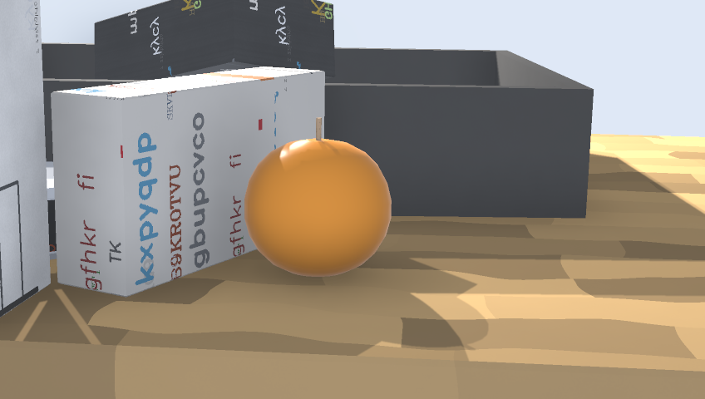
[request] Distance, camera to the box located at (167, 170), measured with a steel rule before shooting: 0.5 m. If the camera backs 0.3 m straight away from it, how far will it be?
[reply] 0.8 m
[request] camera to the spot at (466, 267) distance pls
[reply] 0.55 m
